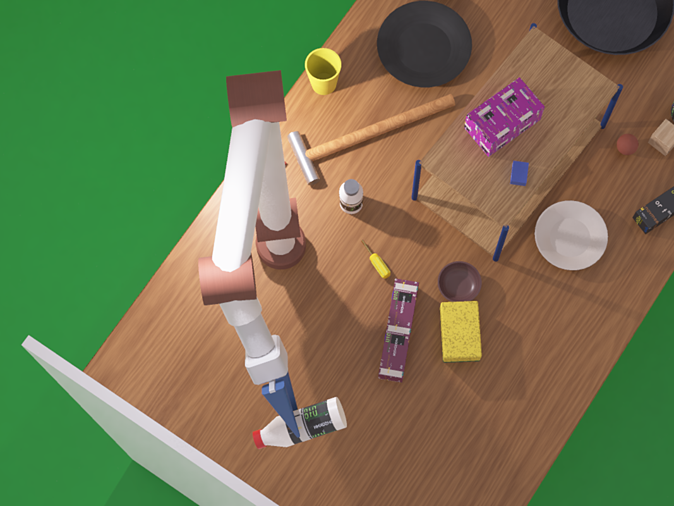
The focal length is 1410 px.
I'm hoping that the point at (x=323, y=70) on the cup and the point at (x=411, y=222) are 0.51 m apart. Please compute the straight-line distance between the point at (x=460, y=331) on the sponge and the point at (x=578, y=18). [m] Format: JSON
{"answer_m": 0.72}
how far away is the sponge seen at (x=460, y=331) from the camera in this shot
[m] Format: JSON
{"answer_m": 2.67}
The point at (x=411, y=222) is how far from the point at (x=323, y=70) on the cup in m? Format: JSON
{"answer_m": 0.37}
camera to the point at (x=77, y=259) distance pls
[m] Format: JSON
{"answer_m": 3.69}
